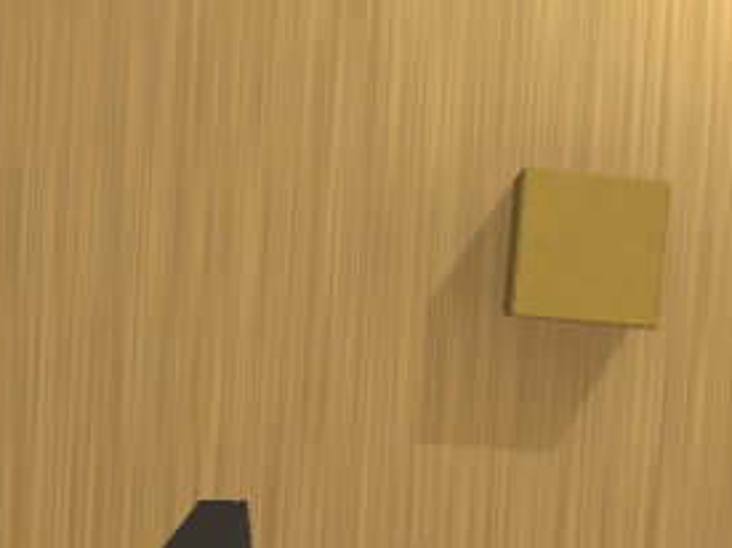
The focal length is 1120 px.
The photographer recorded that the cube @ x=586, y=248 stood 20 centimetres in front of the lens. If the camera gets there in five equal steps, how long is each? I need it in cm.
4
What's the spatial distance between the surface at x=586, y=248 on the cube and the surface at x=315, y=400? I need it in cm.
6.6
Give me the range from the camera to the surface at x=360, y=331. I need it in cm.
23
